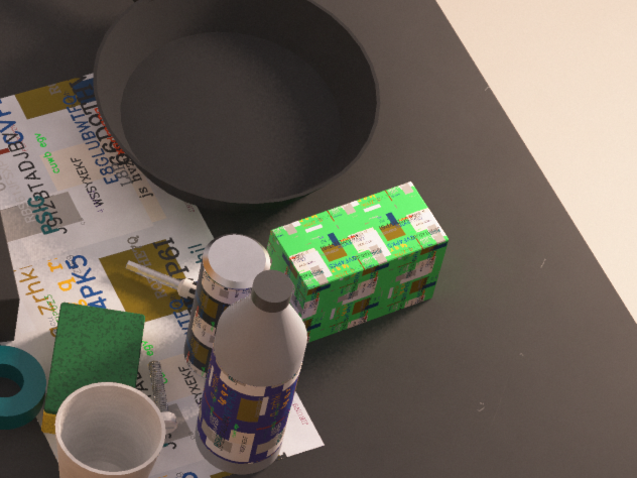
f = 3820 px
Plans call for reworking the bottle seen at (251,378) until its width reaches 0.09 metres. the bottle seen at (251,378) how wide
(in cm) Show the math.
Depth ~ 289.9 cm
Endpoints: (210, 362), (296, 381)
Apparent span = sqrt((296 - 210)**2 + (381 - 362)**2) = 88 px
Physical span = depth * apparent span / focal length = 289.9 * 88 / 3820 = 6.7 cm
